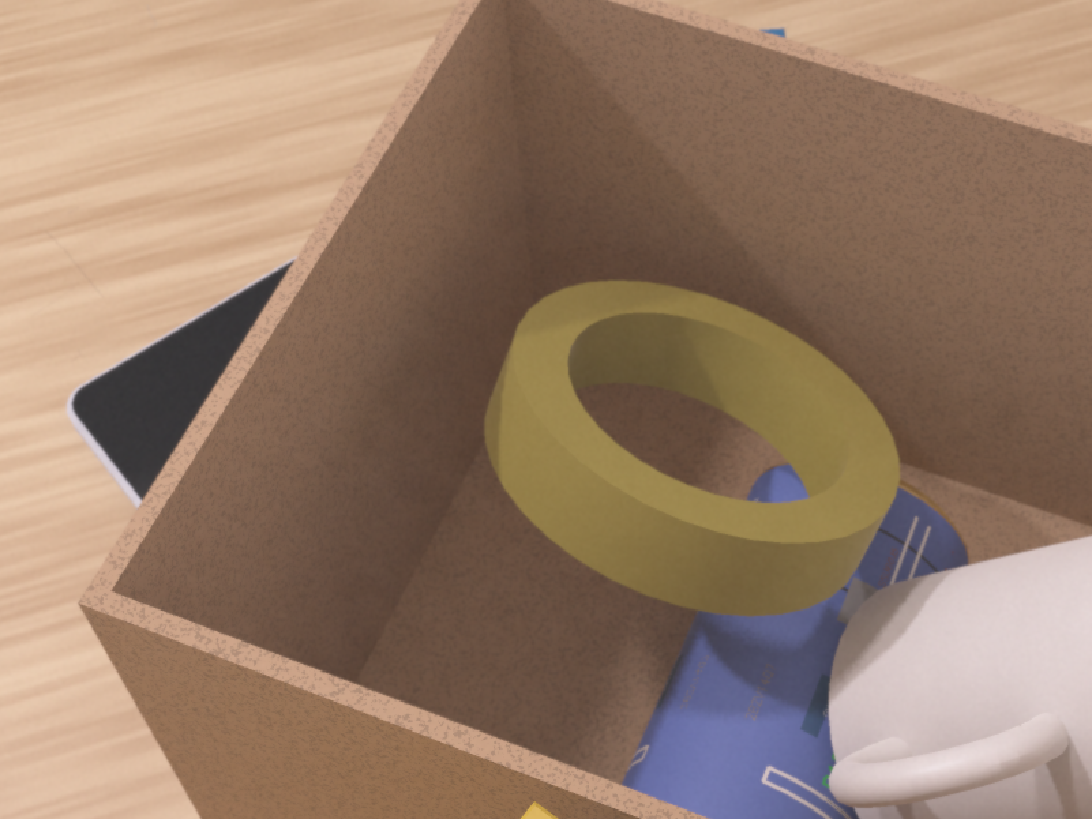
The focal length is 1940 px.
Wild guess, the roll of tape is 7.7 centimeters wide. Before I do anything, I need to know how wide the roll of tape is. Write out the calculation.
Distance ≈ 47.4 cm
Endpoints: (503, 363), (874, 535)
Span in the image = √((874 − 503)² + (535 − 363)²) = 409 px
Actual span = distance × span in the image / focal length = 47.4 × 409 / 1940 = 10.0 cm
